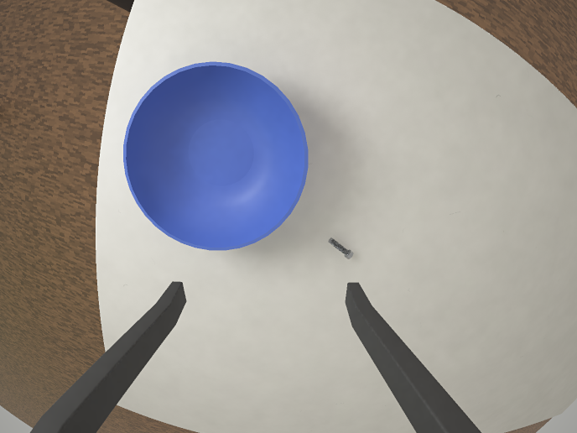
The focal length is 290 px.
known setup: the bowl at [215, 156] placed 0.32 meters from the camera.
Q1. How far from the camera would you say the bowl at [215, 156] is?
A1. 0.32 meters.

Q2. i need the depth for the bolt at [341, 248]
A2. About 0.36 meters.

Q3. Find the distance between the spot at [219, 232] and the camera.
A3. About 0.32 meters.

